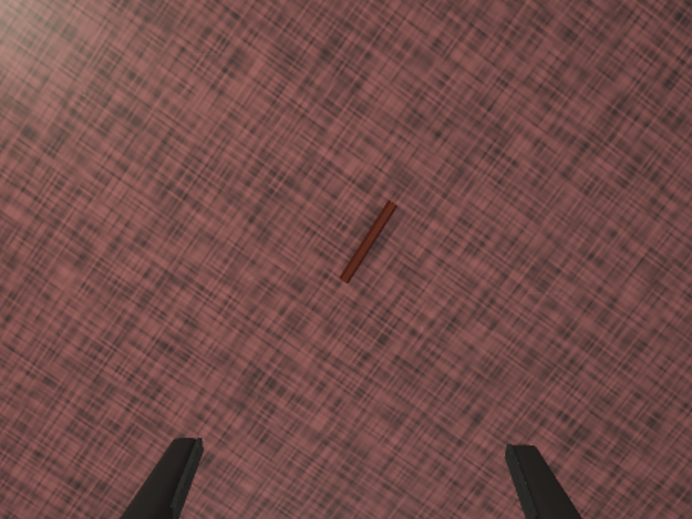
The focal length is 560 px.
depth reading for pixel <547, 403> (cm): 30.6
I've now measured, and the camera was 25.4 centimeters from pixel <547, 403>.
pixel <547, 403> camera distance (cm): 25.4
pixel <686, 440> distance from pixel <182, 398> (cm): 23.1
